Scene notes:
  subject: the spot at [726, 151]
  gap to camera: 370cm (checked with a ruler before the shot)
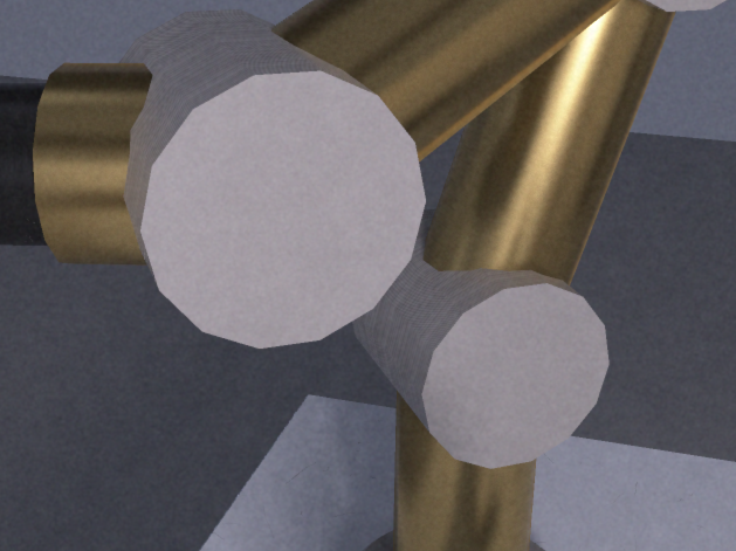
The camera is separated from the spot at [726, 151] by 370cm.
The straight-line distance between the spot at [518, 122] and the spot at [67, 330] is 218cm.
